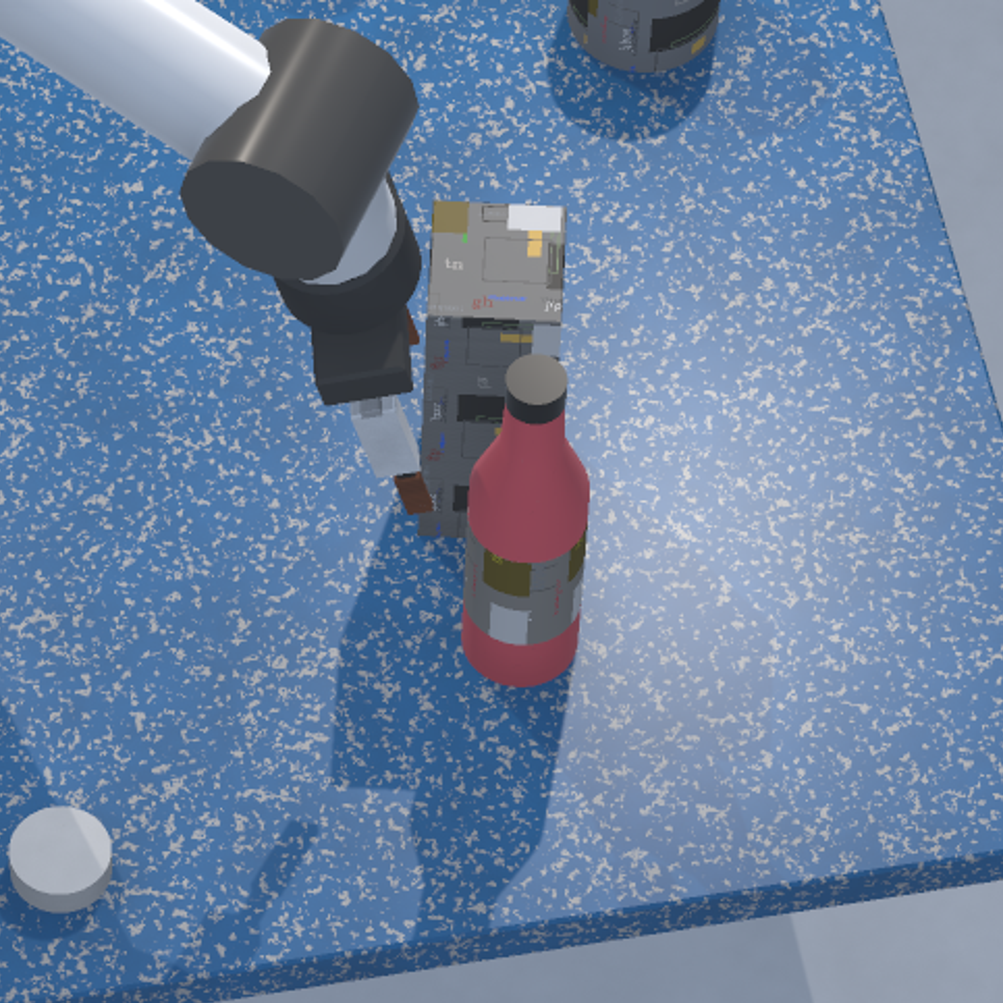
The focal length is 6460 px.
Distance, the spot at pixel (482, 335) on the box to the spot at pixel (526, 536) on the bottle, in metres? 0.1 m
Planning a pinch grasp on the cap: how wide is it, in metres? 0.05 m
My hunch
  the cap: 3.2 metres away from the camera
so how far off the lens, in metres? 3.23 m
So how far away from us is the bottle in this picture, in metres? 3.18 m
